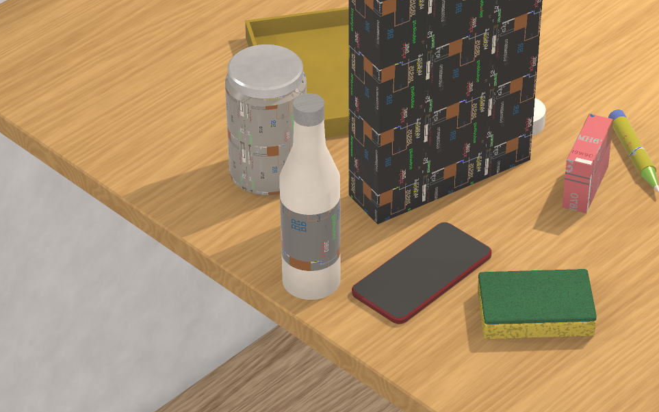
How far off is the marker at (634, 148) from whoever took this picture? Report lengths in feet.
7.3
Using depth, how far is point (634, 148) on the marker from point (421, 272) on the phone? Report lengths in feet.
1
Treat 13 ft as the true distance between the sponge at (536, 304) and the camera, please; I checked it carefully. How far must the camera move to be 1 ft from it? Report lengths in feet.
12
